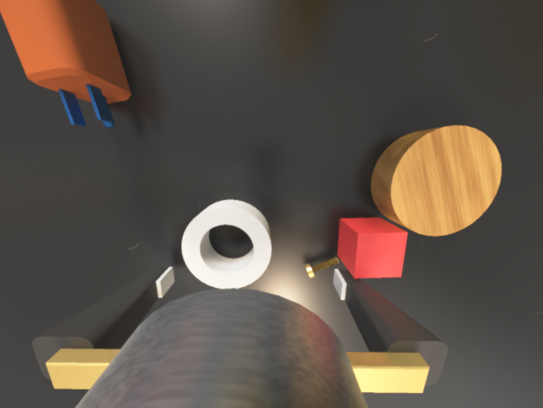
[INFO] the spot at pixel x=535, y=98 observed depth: 0.118 m
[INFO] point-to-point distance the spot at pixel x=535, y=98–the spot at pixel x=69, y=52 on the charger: 0.243 m
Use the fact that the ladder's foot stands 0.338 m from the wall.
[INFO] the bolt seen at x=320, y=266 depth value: 0.134 m
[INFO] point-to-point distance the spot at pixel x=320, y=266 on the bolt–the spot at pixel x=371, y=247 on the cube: 0.038 m
